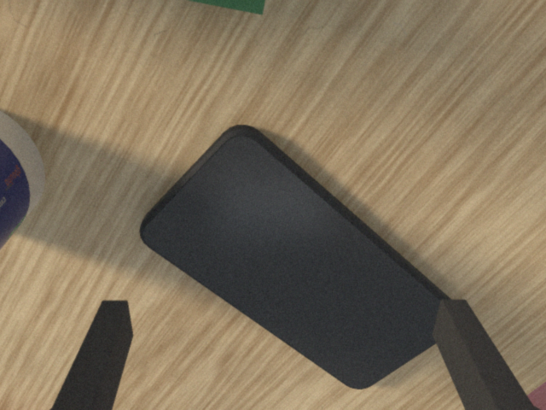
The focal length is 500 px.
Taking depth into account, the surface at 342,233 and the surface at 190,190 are 2.5 inches apart.
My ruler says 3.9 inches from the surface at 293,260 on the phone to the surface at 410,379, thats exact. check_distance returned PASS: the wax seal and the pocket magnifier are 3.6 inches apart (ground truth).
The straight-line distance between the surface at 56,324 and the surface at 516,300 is 8.2 inches.
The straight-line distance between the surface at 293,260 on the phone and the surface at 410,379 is 3.9 inches.
